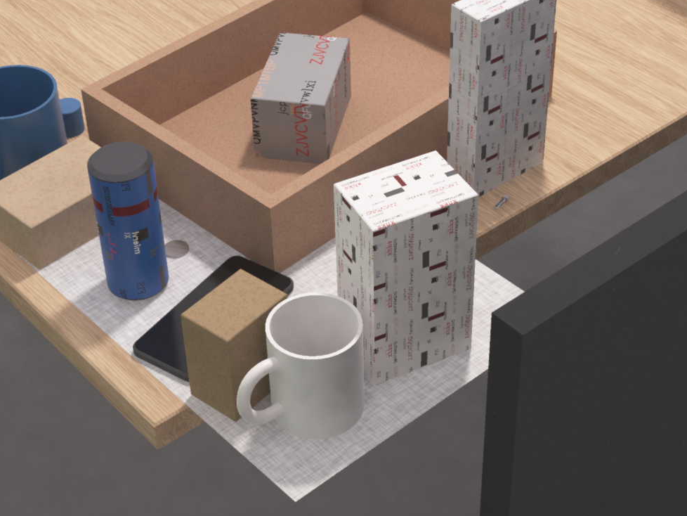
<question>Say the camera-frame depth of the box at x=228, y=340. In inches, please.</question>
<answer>Somewhere near 42 inches.</answer>
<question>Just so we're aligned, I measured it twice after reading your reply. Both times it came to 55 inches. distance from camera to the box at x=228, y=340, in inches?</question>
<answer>The answer is 55 inches.</answer>
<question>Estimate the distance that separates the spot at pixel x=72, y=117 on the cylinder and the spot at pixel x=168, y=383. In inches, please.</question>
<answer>19 inches</answer>
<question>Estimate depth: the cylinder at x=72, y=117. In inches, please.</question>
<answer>The camera is 72 inches from the cylinder at x=72, y=117.</answer>
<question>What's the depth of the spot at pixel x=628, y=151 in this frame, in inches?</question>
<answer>The depth is 72 inches.</answer>
